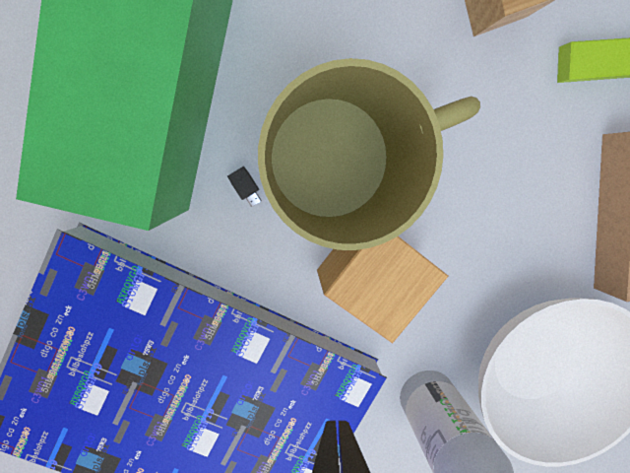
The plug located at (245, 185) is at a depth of 247 millimeters.
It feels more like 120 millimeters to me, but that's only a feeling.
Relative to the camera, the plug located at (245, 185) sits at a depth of 247 millimeters.
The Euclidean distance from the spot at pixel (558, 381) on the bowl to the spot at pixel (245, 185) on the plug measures 284 millimeters.
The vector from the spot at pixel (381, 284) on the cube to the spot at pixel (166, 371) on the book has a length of 152 millimeters.
